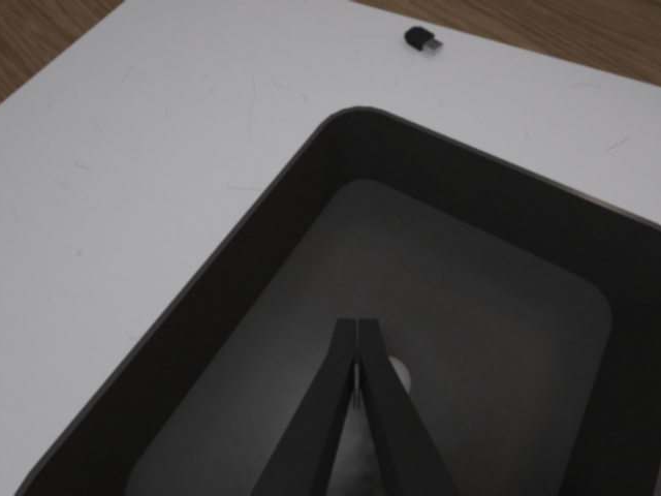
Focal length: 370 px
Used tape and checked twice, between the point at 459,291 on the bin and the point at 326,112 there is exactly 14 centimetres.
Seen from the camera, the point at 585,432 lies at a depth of 13.7 centimetres.
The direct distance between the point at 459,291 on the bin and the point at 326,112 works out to 14 centimetres.
